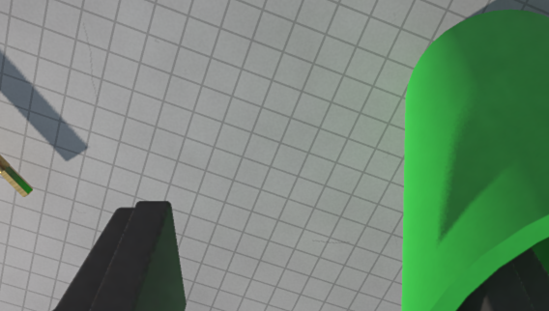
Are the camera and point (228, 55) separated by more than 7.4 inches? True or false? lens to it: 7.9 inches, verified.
true
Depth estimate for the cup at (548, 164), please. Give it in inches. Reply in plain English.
That's 3.6 inches.
